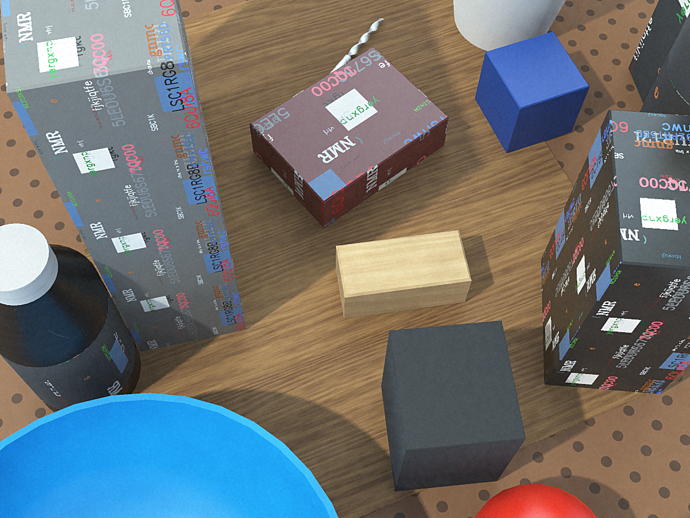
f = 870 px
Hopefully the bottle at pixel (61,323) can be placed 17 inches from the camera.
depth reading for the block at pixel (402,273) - 18 inches.
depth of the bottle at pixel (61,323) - 14 inches.
